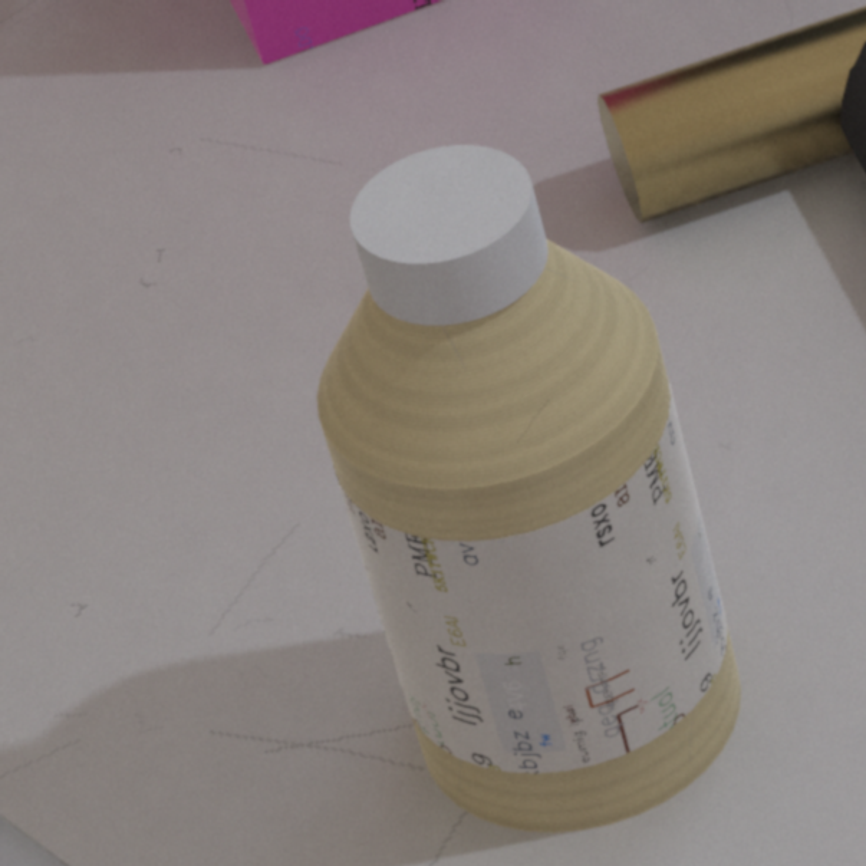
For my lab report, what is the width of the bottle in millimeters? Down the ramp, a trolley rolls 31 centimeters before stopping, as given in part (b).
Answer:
around 57 mm
